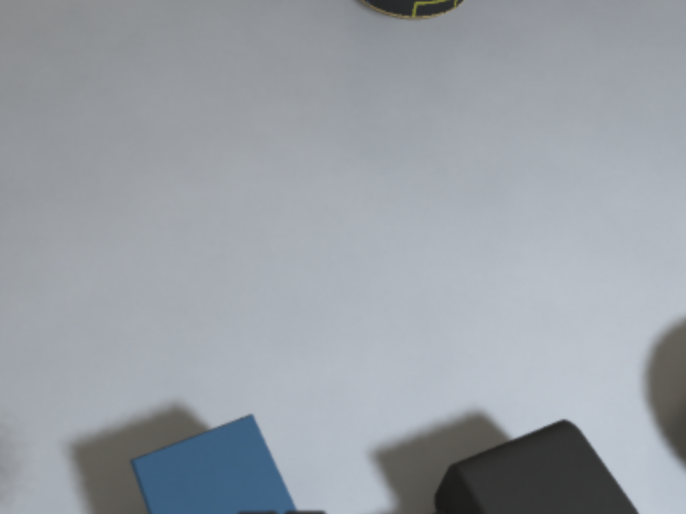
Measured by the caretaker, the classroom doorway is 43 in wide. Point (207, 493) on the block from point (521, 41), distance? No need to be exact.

12 in

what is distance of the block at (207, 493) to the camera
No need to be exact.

9 in

